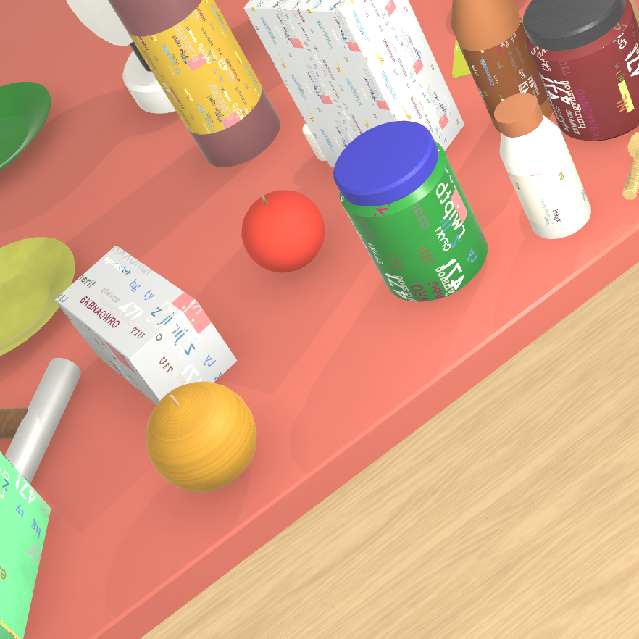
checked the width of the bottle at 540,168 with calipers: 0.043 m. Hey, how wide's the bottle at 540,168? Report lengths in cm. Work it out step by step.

Actual size = 4.3 cm (from the question)
No estimate is needed, so the answer is 4.3 cm.
